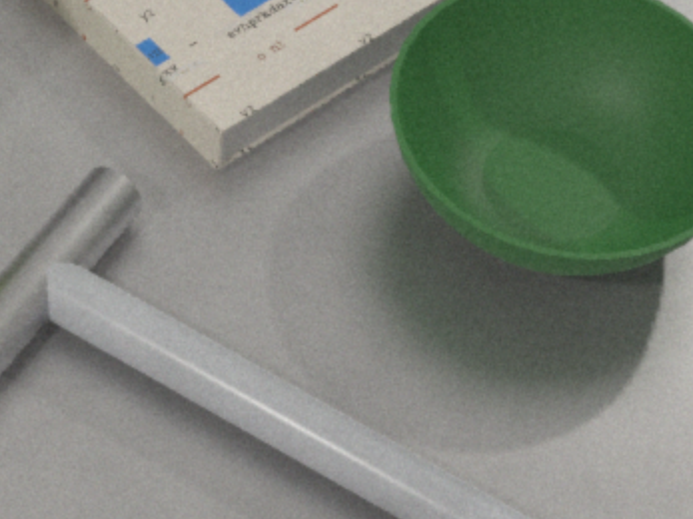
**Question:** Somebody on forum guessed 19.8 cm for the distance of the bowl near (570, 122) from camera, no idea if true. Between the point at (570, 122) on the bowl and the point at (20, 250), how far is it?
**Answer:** I get 25.4 cm.

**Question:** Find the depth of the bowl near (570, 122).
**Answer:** It's 109.9 cm away.

